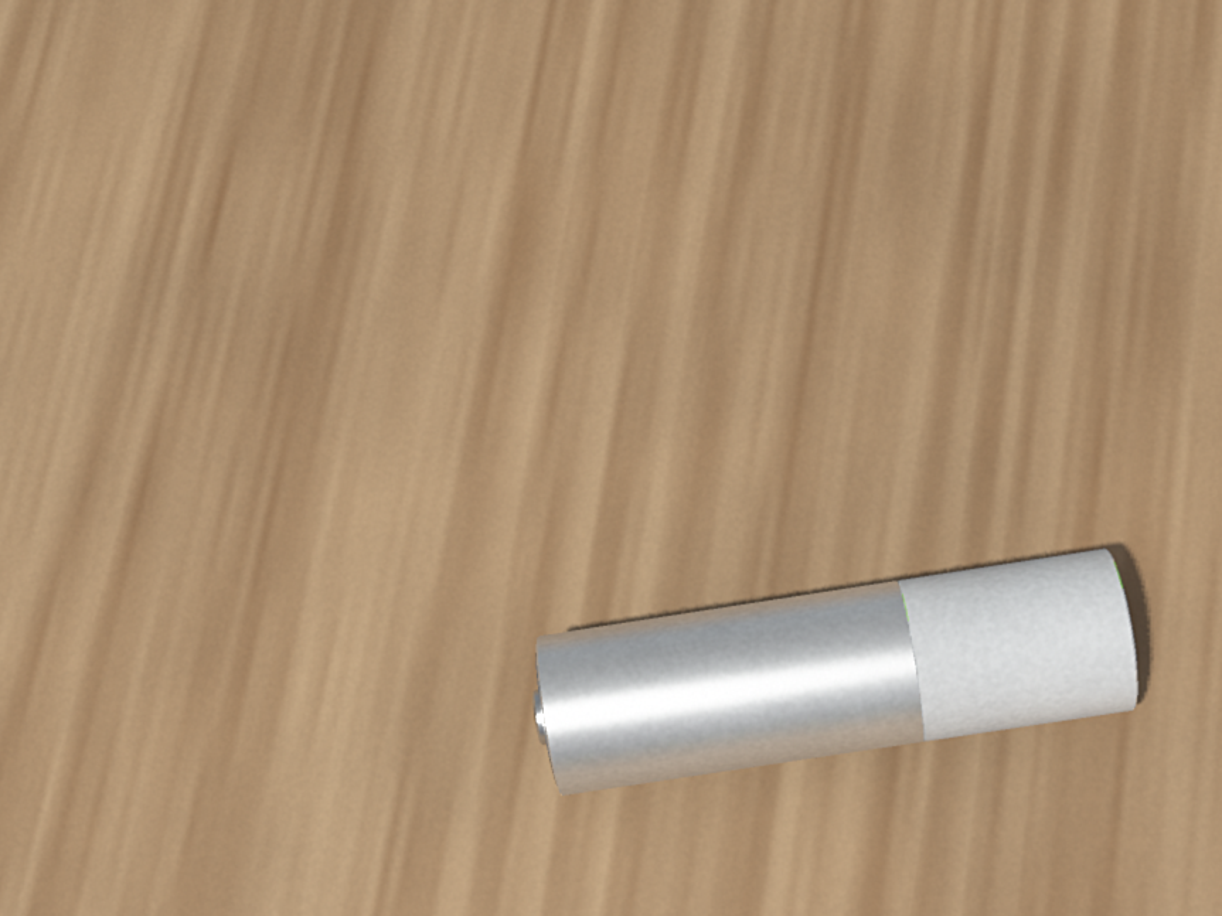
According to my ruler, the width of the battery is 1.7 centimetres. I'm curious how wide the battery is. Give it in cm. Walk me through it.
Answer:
True size ≈ 1.7 cm (as stated)
So the width is 1.7 cm.
